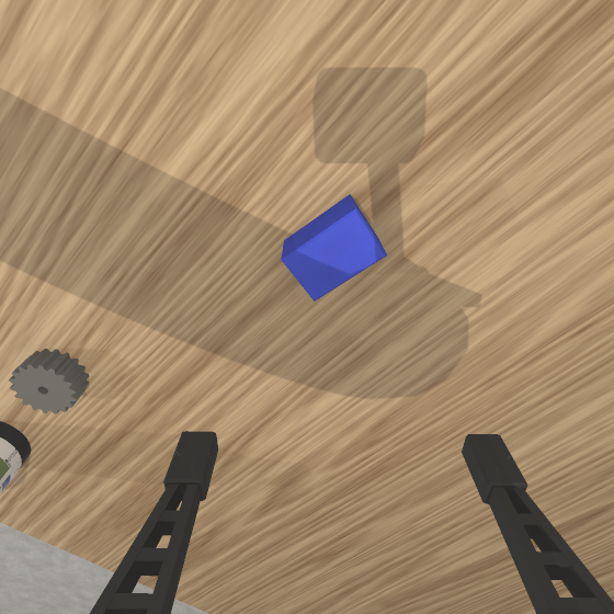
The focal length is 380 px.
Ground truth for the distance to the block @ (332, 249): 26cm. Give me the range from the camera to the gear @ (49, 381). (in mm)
338 millimeters
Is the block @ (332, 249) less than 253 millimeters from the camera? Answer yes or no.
no
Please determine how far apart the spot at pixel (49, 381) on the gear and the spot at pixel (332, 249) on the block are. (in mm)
277 millimeters
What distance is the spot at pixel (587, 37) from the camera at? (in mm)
241 millimeters
